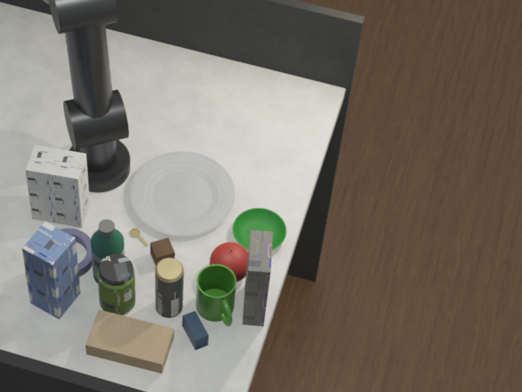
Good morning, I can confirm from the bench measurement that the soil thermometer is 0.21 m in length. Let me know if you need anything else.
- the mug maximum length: 0.11 m.
